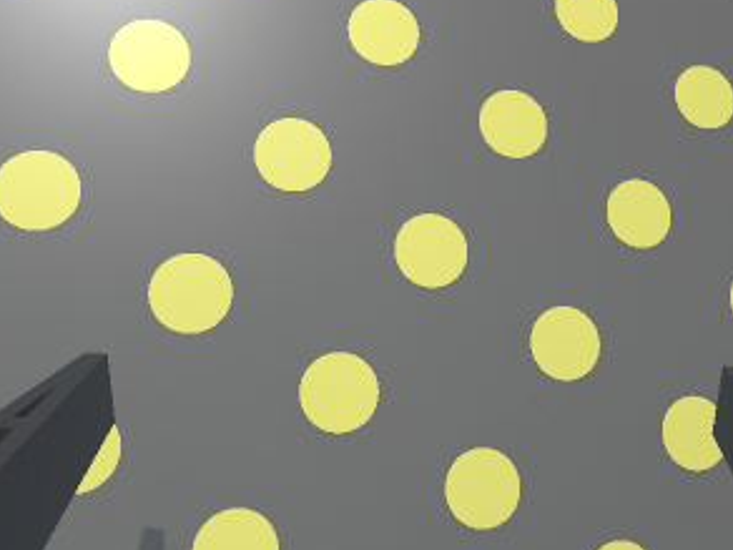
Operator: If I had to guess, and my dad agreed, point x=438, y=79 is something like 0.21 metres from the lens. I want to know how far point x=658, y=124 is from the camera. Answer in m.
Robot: 0.229 metres.
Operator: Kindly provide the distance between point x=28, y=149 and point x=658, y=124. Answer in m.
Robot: 0.165 metres.
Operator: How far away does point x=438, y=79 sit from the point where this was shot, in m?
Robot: 0.219 metres.
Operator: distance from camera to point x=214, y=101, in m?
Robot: 0.208 metres.
